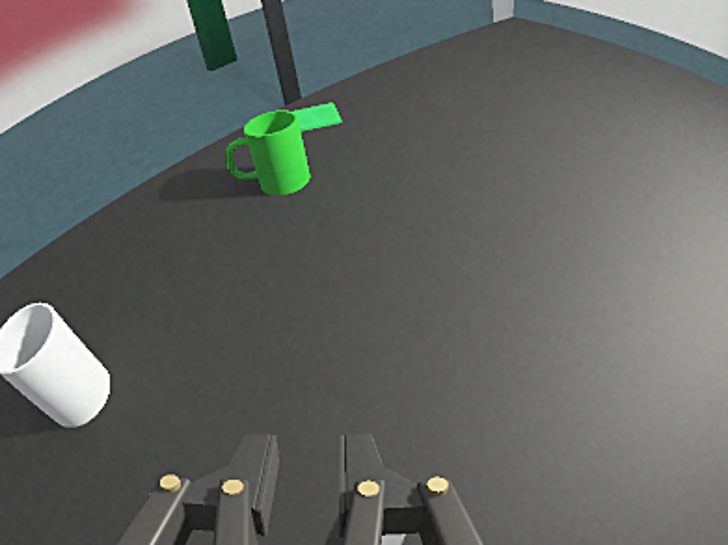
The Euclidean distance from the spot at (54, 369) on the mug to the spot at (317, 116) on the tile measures 58 centimetres.
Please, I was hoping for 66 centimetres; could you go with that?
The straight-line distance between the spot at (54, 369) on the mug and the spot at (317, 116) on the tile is 58 centimetres.
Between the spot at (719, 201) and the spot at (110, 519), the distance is 83 centimetres.
